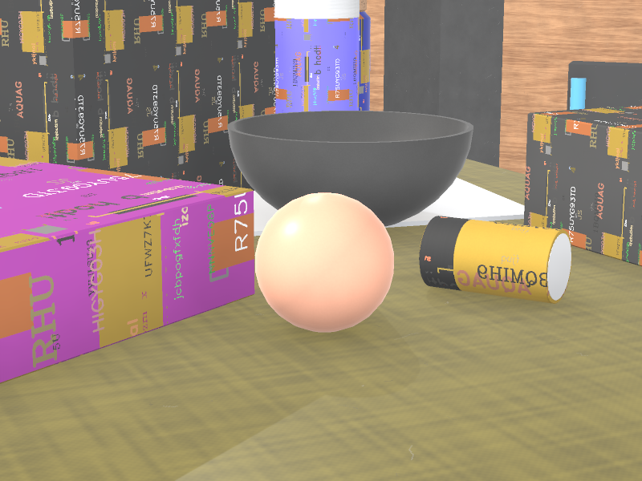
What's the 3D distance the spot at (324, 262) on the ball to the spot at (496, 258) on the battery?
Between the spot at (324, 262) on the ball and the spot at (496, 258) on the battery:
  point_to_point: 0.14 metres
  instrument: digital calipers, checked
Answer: 0.14 metres
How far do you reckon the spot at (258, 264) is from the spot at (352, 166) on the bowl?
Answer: 0.225 metres
